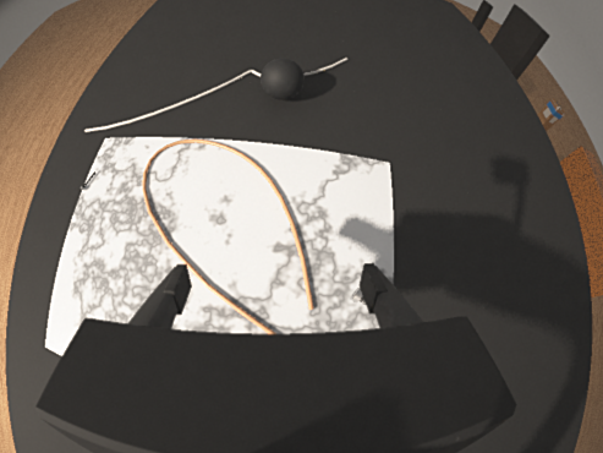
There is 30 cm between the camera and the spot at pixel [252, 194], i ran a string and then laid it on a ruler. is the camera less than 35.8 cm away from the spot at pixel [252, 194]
yes
